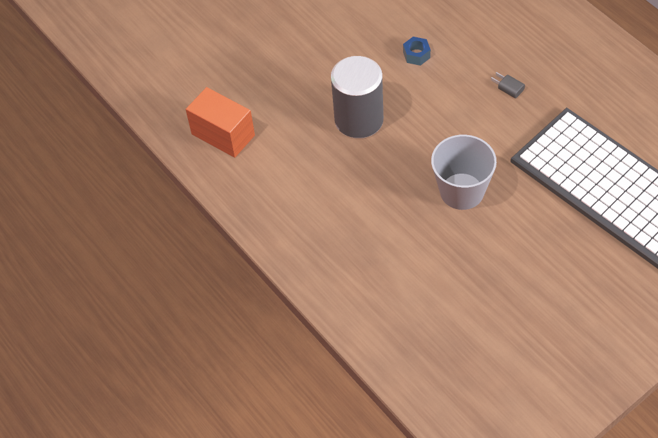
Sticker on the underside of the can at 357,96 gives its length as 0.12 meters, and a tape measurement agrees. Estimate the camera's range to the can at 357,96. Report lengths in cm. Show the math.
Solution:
Physical size = 12.0 cm (given)
Edges: (355, 56), (359, 137)
Apparent size = sqrt((359 - 355)^2 + (137 - 56)^2) = 81 px
Focal length ≈ 1230 px
Distance from the camera = focal length * physical size / apparent size = 1230 * 12.0 / 81 = 182.2 cm
